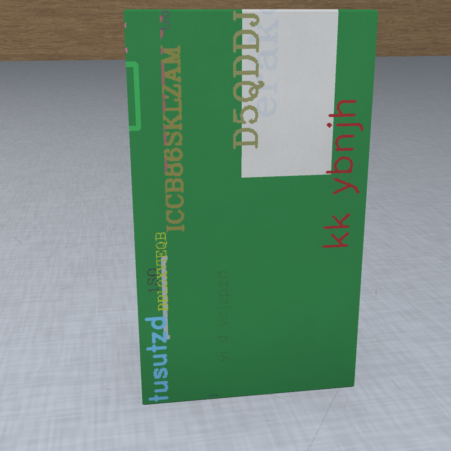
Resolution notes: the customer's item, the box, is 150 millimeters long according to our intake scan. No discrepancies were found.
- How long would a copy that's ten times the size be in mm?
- Going by the figure you gave, it's 1500 millimeters.
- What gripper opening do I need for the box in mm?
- 88 millimeters wide.
